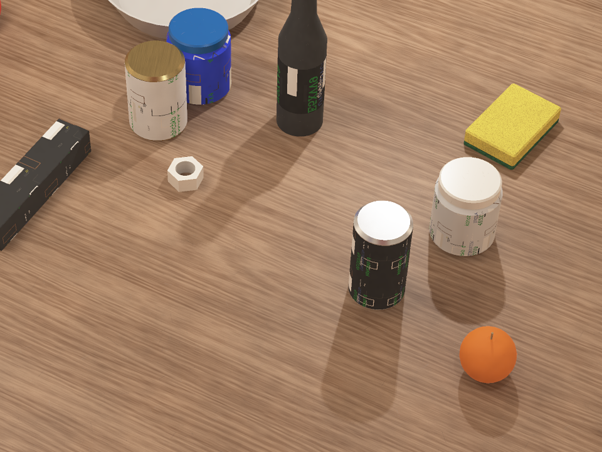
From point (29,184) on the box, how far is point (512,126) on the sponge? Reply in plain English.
Roughly 0.61 m in a straight line.
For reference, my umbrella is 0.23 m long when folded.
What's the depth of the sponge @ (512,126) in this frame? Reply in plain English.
I'd estimate 1.91 m.
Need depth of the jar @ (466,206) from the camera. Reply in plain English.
The camera is 1.73 m from the jar @ (466,206).
